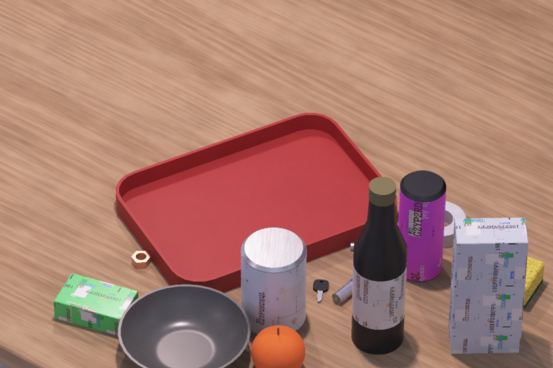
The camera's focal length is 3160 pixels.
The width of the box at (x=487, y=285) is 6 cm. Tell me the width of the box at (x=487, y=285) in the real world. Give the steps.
Physical span = 6.0 cm (given)
No estimate is needed, so the answer is 6.0 cm.
